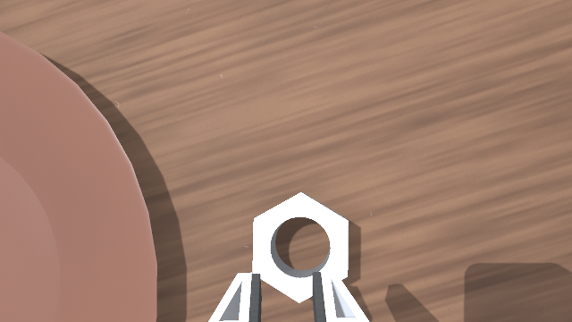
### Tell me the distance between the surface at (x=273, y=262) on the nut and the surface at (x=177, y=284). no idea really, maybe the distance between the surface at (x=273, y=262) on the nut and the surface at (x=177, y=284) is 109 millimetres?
52 millimetres

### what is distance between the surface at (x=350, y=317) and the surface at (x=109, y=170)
135 millimetres

